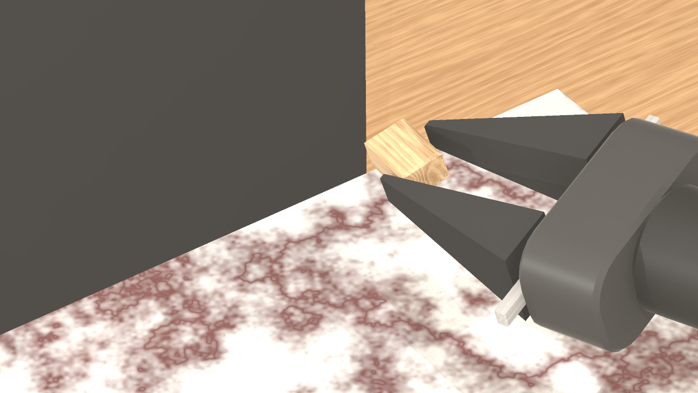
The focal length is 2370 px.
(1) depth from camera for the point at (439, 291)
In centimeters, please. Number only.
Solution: 137.6
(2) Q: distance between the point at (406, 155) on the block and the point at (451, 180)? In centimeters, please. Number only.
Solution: 35.8
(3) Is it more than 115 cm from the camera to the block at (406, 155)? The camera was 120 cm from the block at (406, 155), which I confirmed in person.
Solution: yes
